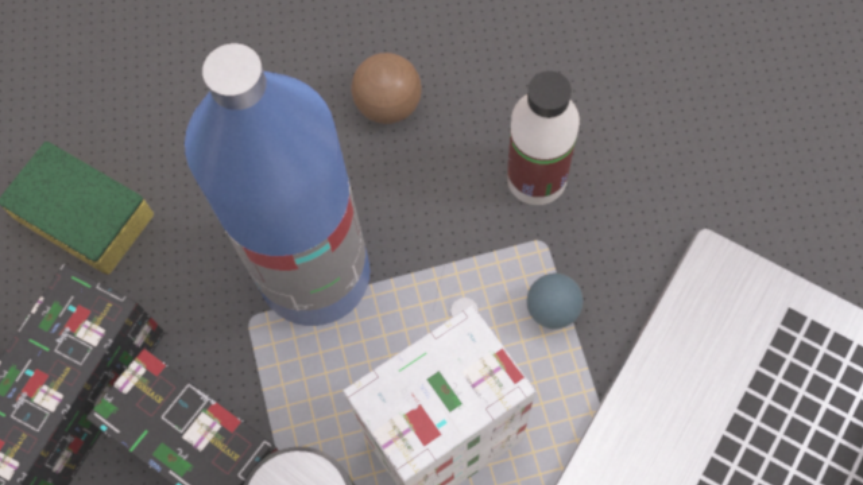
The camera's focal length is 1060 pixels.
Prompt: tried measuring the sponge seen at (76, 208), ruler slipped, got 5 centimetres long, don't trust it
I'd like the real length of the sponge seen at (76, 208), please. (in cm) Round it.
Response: 10 centimetres.

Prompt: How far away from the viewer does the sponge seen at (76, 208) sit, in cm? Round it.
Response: 82 centimetres.

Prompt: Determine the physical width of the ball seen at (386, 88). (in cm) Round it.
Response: 5 centimetres.

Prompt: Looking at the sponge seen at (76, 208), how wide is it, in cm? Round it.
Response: 7 centimetres.

